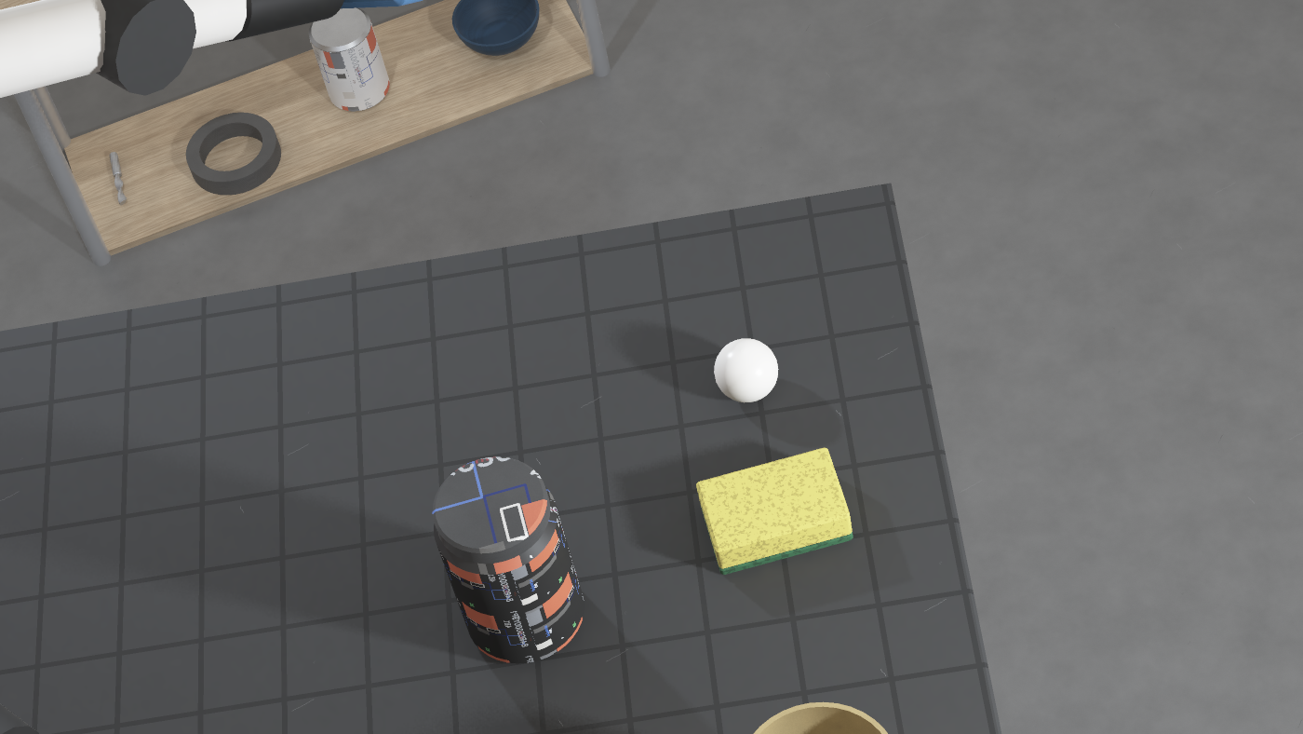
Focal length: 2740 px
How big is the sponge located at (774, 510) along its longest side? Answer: 0.09 m.
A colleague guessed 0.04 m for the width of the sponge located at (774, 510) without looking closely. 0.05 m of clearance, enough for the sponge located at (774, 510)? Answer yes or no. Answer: No.
